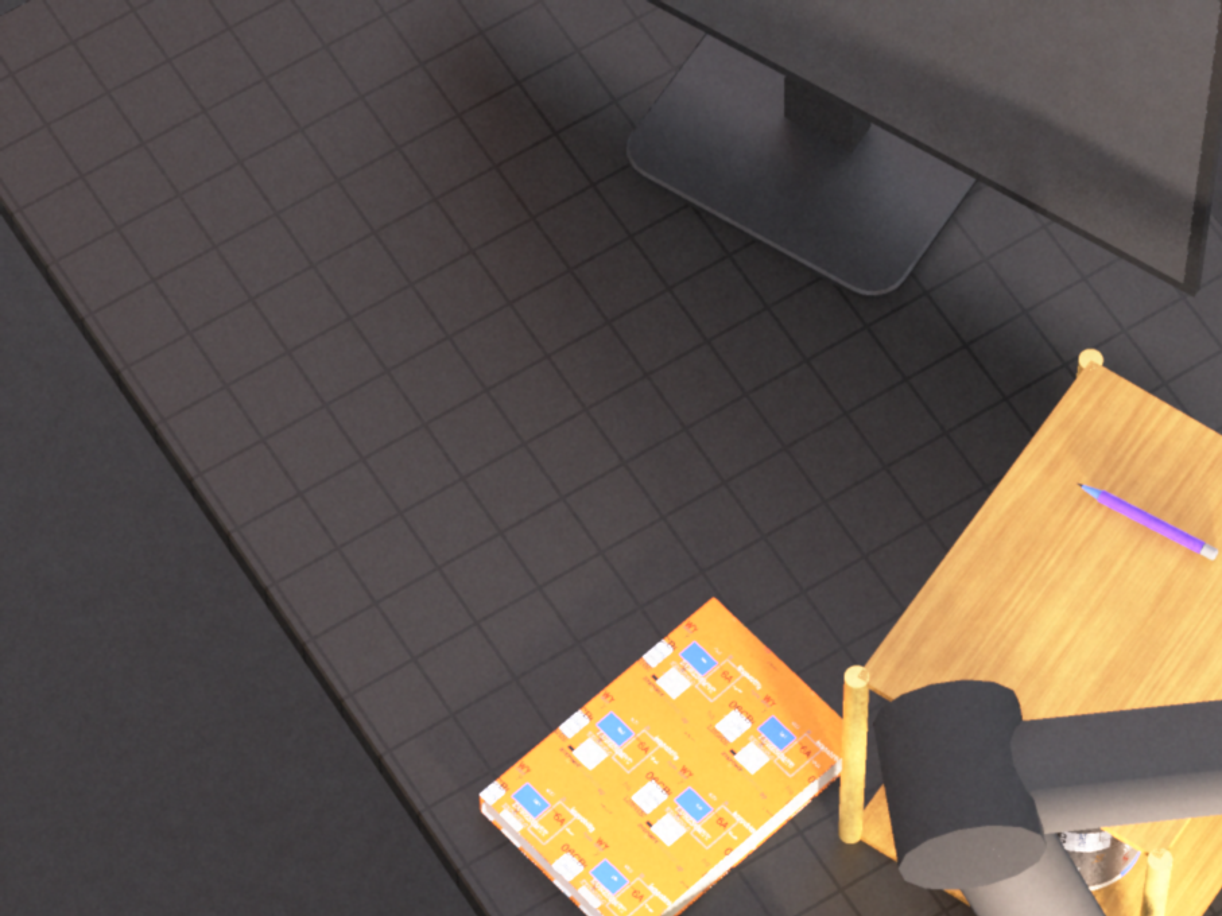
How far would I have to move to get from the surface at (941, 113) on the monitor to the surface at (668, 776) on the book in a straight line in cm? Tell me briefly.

Roughly 48 cm in a straight line.

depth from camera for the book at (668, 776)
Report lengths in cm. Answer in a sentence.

That's 400 cm.

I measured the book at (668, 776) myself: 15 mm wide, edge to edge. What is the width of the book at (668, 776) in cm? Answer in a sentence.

It looks closer to 15 cm, so I'd double-check that 15 mm.

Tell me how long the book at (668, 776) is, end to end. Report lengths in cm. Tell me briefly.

Around 21 cm long.

